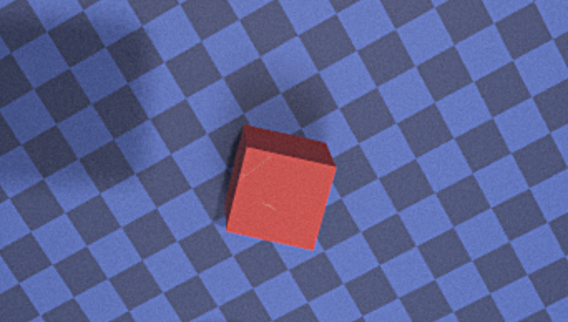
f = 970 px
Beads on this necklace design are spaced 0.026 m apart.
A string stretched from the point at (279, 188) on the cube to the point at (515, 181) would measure 0.068 m.
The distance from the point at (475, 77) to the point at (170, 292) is 0.1 m.
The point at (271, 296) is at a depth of 0.269 m.
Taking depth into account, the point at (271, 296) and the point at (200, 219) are 0.03 m apart.
